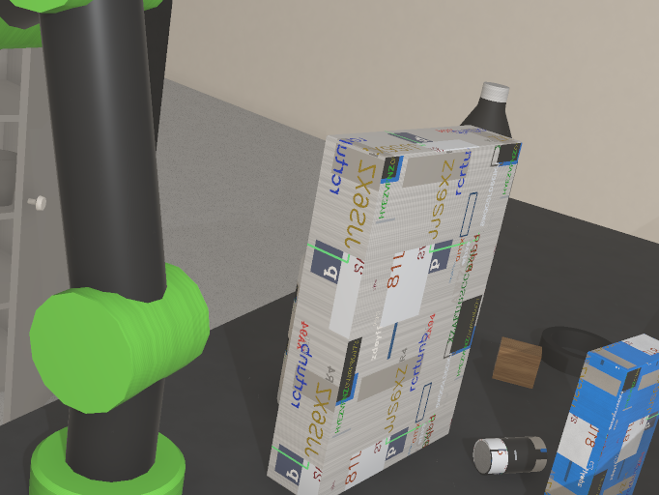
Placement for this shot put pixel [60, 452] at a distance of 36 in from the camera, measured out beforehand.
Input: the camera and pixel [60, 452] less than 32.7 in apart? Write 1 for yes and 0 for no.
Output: 0
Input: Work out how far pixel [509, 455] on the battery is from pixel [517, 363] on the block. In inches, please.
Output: 11
